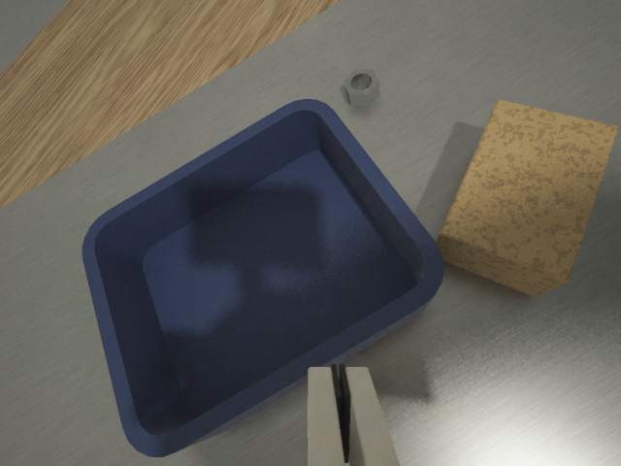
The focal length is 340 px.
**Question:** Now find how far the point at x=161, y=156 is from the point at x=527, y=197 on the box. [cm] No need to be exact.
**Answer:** roughly 21 cm

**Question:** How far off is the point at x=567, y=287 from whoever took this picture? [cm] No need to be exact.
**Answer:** roughly 15 cm

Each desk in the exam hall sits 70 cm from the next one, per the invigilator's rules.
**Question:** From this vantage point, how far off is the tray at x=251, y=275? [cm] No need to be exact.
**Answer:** roughly 18 cm

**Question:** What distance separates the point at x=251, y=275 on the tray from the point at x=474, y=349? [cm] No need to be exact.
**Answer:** roughly 11 cm

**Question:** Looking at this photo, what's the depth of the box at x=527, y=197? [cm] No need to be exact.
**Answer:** roughly 14 cm

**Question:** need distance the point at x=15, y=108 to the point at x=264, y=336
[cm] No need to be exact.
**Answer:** roughly 30 cm

